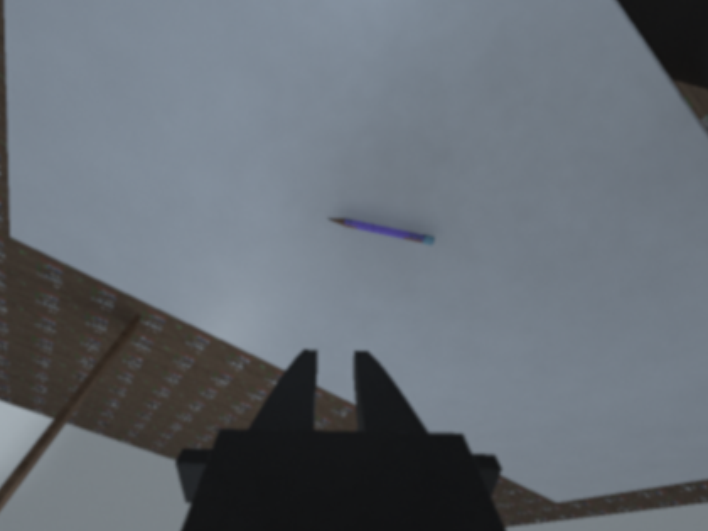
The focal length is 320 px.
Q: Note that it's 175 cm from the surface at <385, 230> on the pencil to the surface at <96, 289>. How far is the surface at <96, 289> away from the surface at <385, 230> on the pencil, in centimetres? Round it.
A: No need to estimate: it's 175 cm.
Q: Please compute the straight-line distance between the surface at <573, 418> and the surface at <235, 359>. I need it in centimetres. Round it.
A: It comes to 166 cm.
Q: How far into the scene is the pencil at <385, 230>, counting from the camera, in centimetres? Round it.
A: It's 27 cm away.
